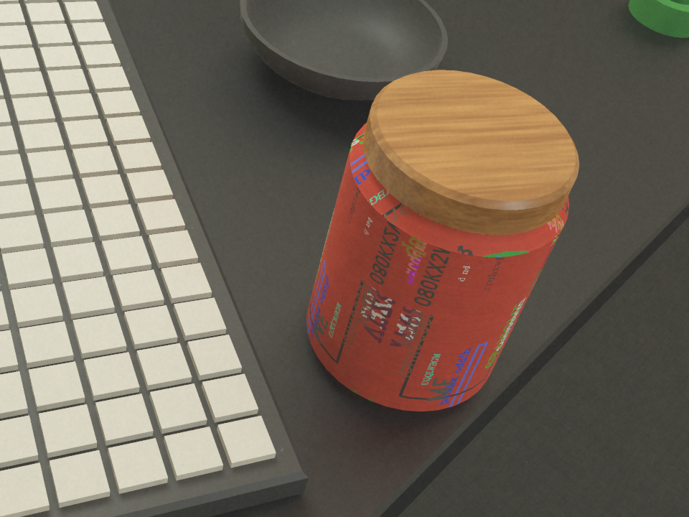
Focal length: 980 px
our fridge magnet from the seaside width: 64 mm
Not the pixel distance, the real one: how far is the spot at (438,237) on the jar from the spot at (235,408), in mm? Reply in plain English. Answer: Roughly 96 mm.
